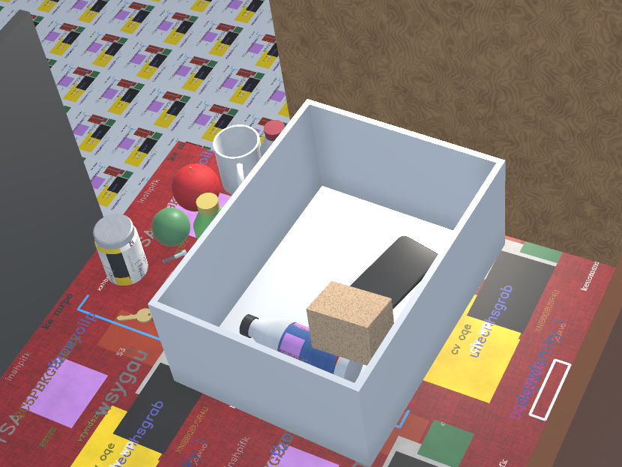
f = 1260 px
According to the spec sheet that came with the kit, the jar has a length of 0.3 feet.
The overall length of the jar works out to 0.3 feet.
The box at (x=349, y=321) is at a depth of 4.5 feet.
